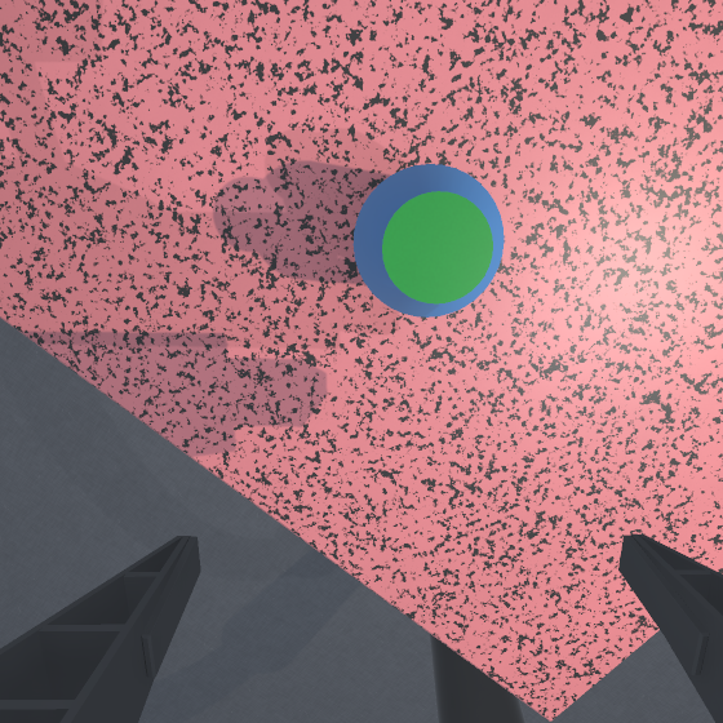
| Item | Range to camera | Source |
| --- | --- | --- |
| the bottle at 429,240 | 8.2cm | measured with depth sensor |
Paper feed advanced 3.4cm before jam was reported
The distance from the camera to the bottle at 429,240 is 8.2cm.
